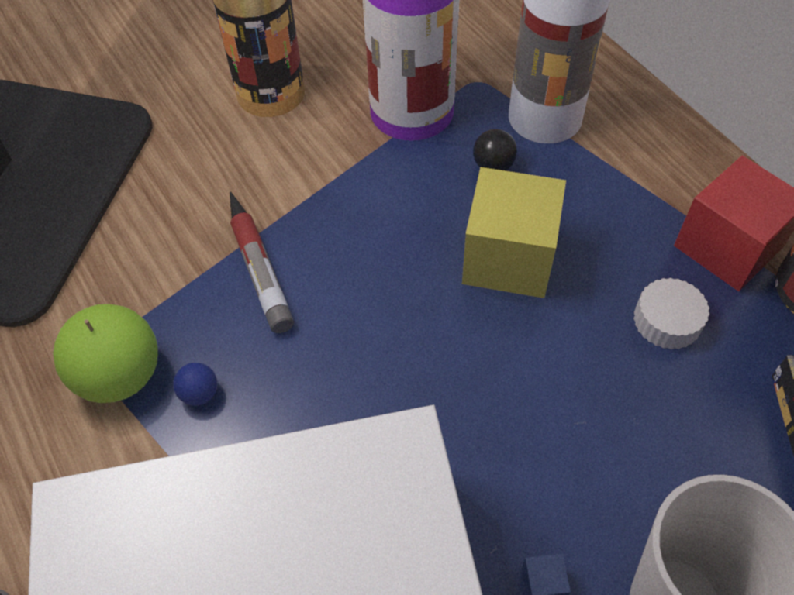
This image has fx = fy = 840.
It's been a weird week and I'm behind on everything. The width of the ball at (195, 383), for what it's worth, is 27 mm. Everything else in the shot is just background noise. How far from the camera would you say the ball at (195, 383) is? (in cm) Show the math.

Actual span = 2.7 cm (from the question)
Endpoints: (179, 399), (210, 368)
Span in the image = sqrt((210 - 179)^2 + (399 - 368)^2) = 44 px
Distance = focal length * actual span / span in the image = 840 * 2.7 / 44 = 51.5 cm
